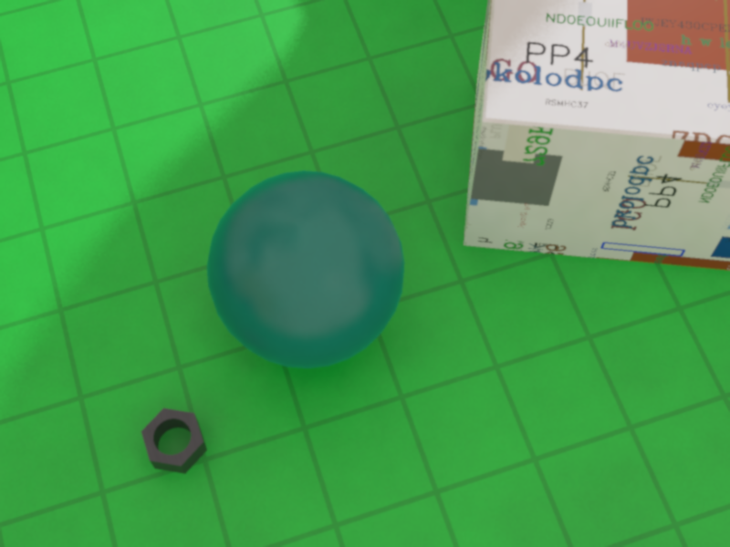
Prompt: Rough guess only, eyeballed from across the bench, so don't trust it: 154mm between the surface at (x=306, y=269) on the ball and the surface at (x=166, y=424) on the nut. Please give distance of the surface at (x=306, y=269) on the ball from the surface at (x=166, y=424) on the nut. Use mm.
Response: 70mm.

